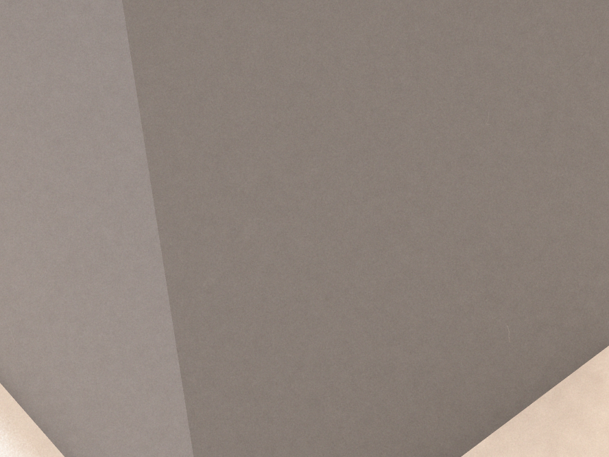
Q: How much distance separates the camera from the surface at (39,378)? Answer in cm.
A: About 35.8 cm from the camera.
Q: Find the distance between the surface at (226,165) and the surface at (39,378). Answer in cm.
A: About 16.4 cm, straight-line.
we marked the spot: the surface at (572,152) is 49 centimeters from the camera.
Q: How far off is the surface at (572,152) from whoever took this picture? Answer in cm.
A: The answer is 49 cm.
